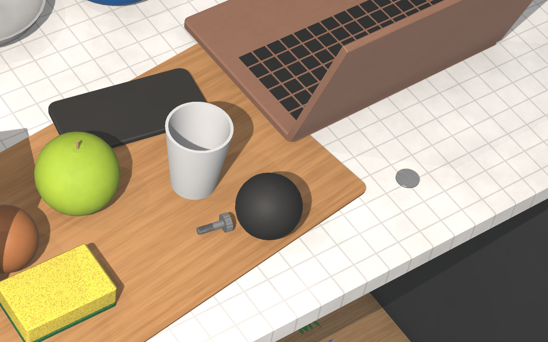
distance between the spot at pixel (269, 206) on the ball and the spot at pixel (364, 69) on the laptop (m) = 0.17
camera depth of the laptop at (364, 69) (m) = 1.37
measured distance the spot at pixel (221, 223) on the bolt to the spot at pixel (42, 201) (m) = 0.18
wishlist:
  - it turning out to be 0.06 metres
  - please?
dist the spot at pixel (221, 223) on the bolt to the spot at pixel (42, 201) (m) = 0.18
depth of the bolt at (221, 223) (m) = 1.36
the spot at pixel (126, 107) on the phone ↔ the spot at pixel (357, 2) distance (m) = 0.31
